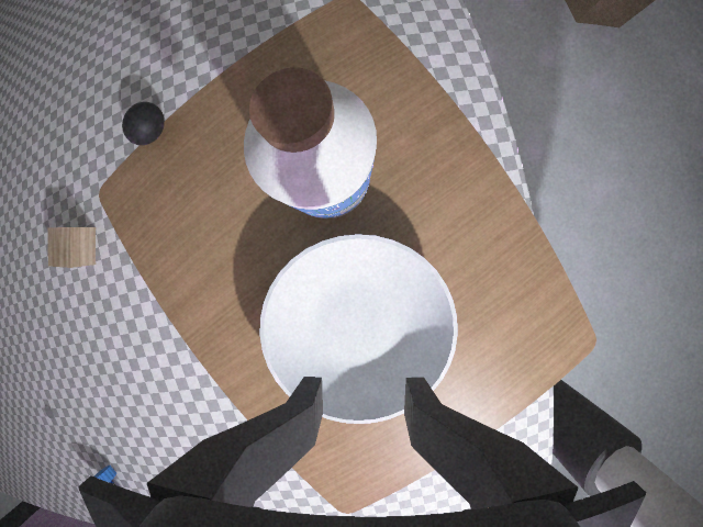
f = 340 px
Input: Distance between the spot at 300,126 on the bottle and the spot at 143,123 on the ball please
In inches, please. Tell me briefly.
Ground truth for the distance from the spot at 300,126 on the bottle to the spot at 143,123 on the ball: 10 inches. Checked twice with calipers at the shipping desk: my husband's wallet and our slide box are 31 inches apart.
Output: 10 inches
